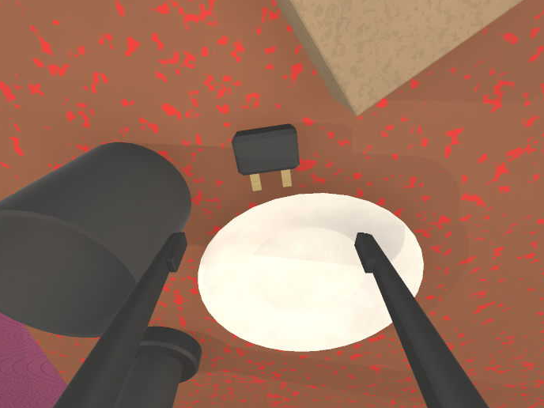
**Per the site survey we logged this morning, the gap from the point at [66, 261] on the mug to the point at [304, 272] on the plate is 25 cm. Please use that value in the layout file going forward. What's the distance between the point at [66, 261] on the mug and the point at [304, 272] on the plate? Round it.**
25 cm.

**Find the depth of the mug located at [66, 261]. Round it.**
23 cm.

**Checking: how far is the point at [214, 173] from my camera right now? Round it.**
26 cm.

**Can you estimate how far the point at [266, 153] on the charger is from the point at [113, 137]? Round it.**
15 cm.

